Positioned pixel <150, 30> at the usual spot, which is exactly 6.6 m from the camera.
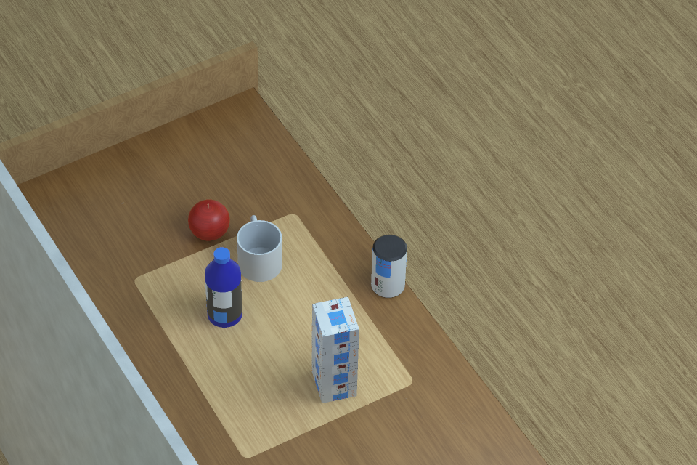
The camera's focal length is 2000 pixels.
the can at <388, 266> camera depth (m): 4.7
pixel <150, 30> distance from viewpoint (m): 6.6
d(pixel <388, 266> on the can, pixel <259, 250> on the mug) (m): 0.4
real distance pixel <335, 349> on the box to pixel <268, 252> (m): 0.4
